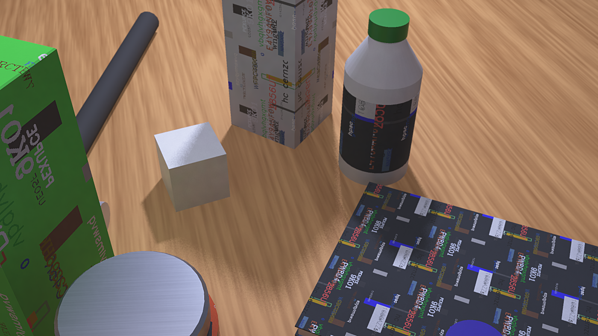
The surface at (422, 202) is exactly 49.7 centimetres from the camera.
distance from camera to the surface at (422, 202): 49.7 centimetres.
